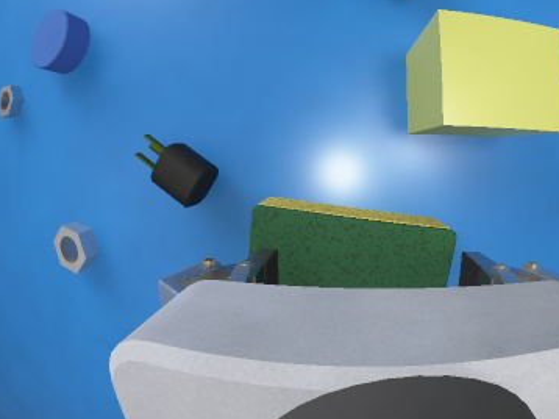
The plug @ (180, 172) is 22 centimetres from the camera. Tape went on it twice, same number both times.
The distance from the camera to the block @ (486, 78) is 13 centimetres.
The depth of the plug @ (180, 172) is 22 centimetres.
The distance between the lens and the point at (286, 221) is 20 centimetres.
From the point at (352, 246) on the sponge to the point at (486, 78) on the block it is 12 centimetres.
